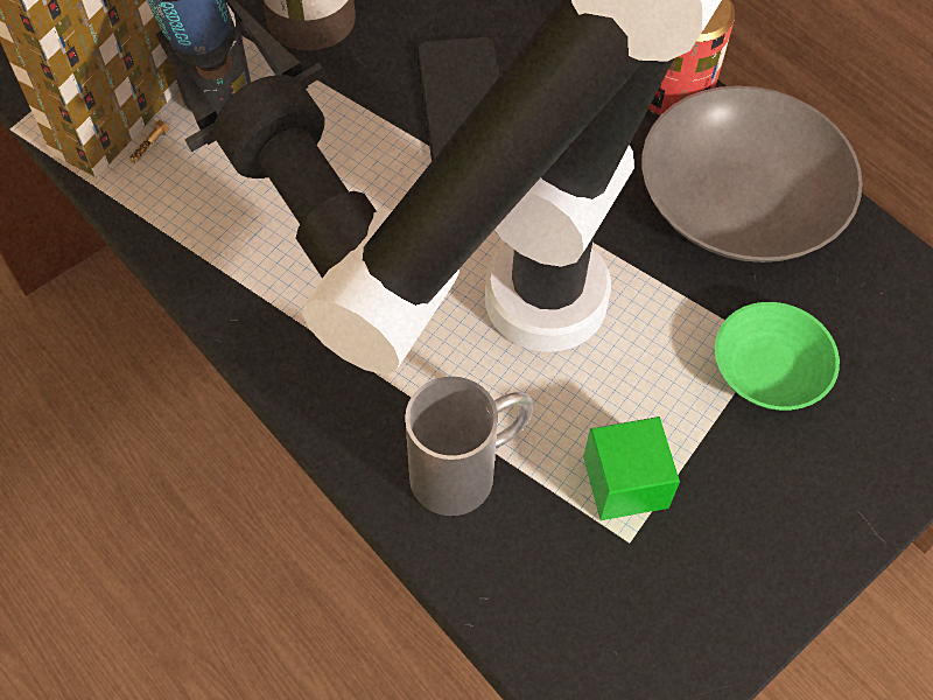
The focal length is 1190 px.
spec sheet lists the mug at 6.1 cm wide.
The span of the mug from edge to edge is 6.1 cm.
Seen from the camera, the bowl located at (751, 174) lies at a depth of 92.5 cm.
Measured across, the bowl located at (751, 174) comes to 16.1 cm.
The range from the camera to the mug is 79.6 cm.
